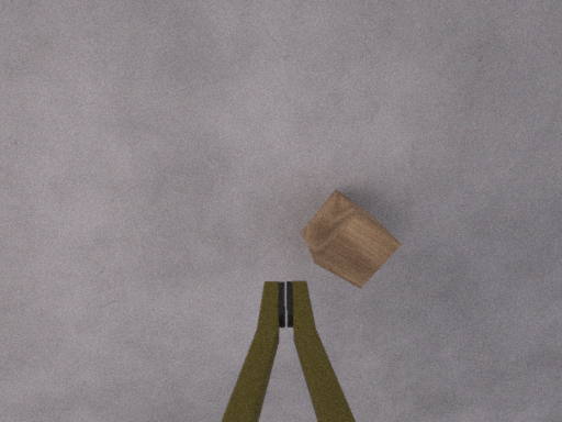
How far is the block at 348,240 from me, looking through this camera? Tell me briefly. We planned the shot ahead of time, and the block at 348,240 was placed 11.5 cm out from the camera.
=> 11.5 cm, going by the figure you gave.
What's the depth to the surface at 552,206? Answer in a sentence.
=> It's 15.6 cm away.
